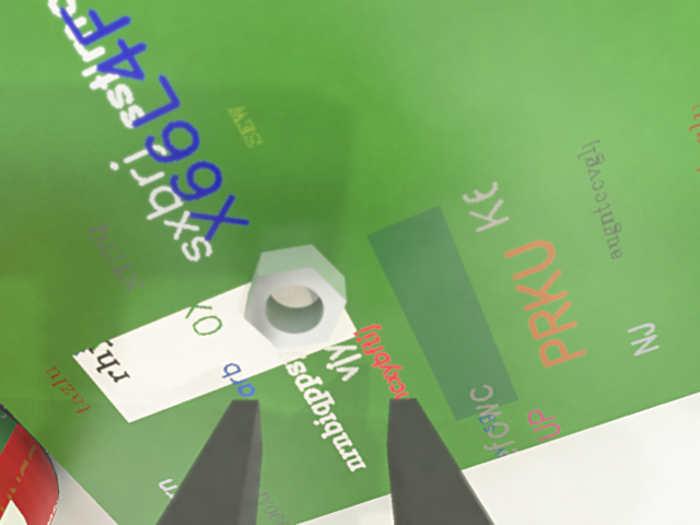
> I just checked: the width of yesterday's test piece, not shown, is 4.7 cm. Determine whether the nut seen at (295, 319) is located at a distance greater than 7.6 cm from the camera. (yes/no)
yes
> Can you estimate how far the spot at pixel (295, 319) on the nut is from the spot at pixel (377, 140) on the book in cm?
around 3.6 cm
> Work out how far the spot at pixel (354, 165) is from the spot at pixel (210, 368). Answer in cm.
around 5.2 cm
